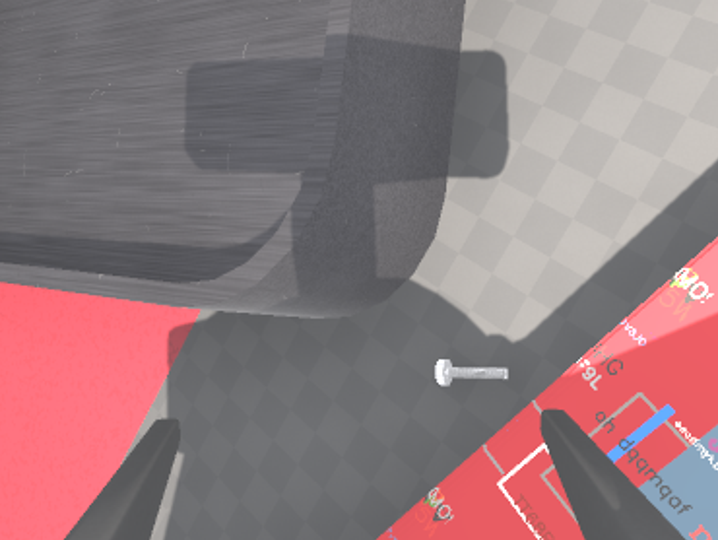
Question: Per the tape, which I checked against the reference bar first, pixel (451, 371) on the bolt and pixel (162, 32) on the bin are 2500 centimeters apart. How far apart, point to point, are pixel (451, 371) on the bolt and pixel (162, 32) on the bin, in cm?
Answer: About 18.1 centimeters, going by the photo. Is 2500 centimeters a typo?

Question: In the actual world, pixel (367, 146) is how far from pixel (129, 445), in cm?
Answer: Roughly 16.1 centimeters.

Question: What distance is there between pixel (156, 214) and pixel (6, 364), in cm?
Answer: Roughly 10.9 centimeters.

